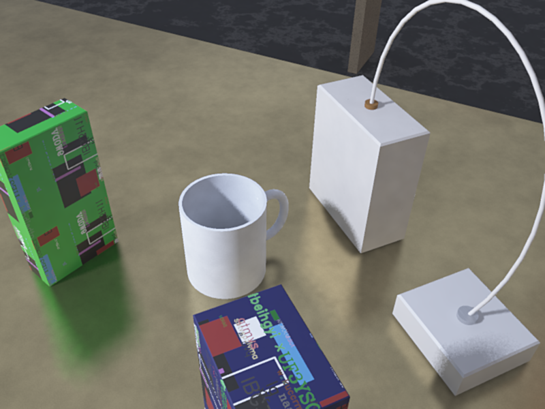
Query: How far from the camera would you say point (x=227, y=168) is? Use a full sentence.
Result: Point (x=227, y=168) has a depth from the camera of 75 cm.
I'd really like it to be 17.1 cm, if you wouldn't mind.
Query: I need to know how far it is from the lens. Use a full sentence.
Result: The range from the camera to point (x=227, y=168) is 75 cm.
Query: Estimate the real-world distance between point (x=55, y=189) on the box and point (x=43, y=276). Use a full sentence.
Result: The vector from point (x=55, y=189) on the box to point (x=43, y=276) has a length of 10.8 cm.
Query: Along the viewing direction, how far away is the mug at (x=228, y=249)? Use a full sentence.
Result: The camera is separated from the mug at (x=228, y=249) by 53.3 cm.
